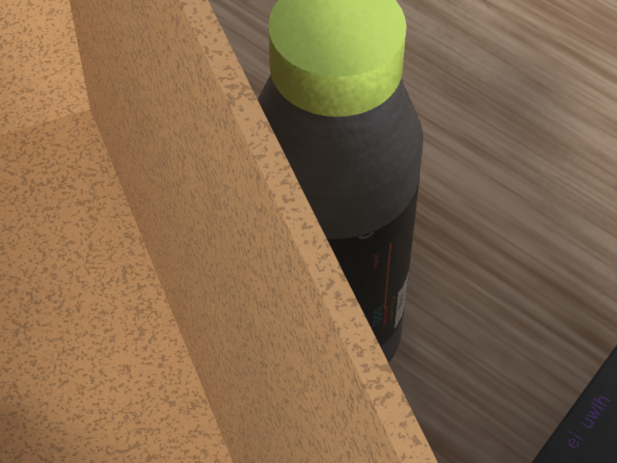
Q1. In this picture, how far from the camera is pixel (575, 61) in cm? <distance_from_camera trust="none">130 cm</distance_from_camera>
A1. 46.3 centimetres from the camera.

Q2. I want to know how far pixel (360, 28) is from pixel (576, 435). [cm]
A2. Close to 10 centimetres.

